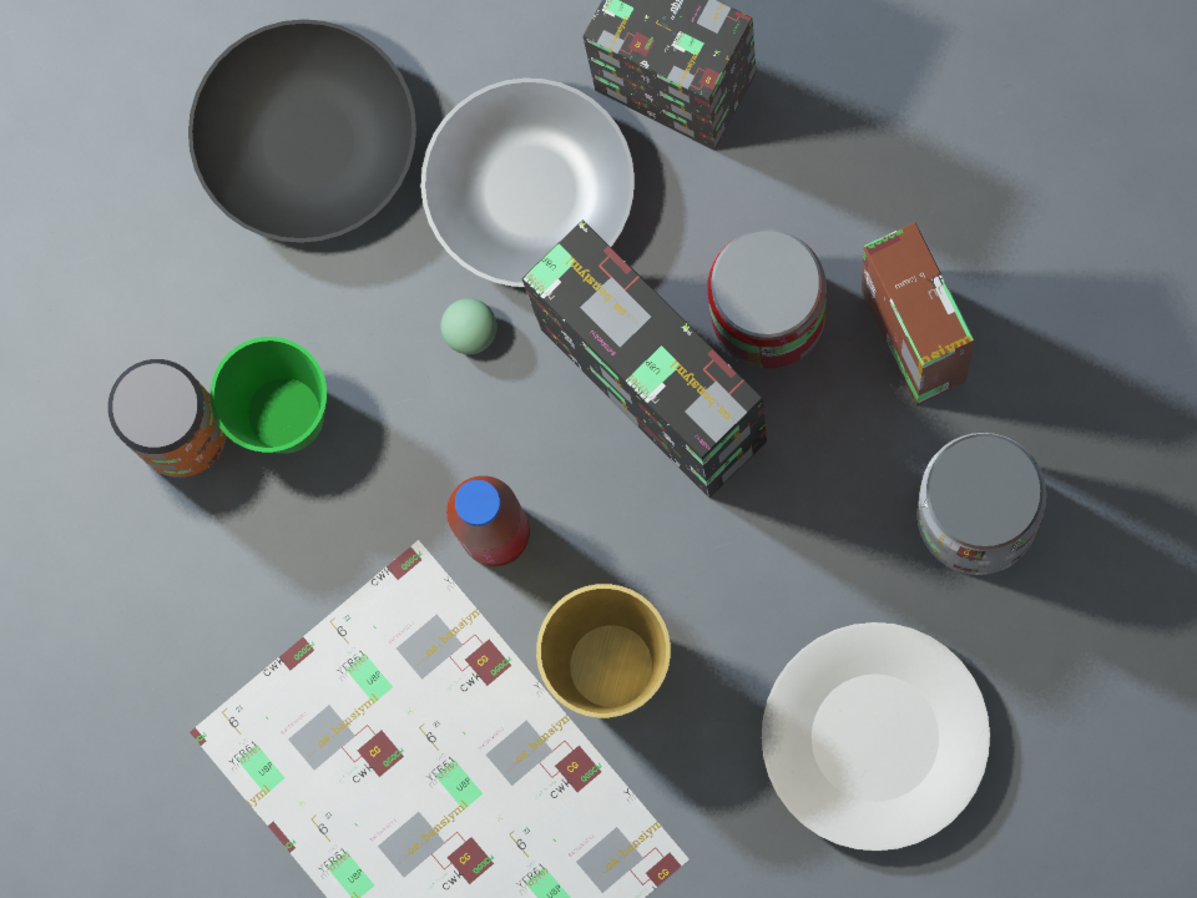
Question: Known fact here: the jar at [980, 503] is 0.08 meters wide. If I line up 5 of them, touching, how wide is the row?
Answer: Going by the figure you gave, it's 0.4 meters.

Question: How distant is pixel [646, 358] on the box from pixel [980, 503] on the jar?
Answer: I get 0.24 meters.

